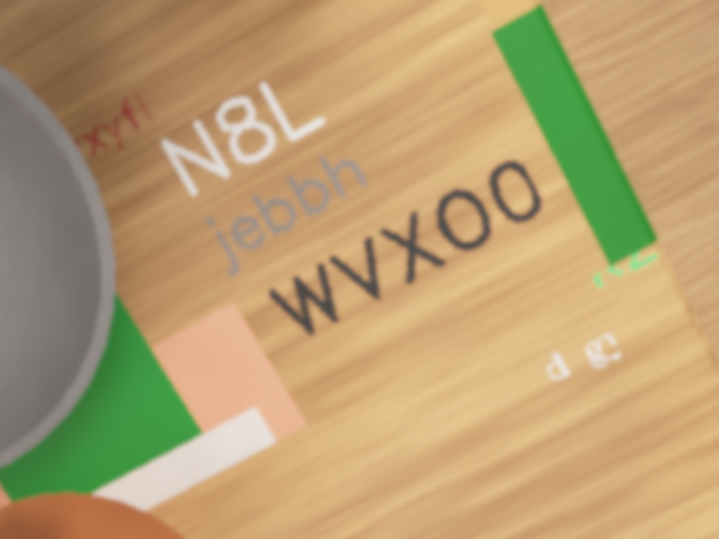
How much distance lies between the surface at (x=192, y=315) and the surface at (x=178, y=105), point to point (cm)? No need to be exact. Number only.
5
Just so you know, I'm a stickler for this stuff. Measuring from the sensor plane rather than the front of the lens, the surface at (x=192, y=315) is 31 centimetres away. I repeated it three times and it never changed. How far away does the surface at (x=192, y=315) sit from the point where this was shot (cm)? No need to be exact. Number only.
31
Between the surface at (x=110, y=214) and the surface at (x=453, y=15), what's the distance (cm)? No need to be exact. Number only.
9
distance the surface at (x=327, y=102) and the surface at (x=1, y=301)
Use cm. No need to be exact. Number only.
9
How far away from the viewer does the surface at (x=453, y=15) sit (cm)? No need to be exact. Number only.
29
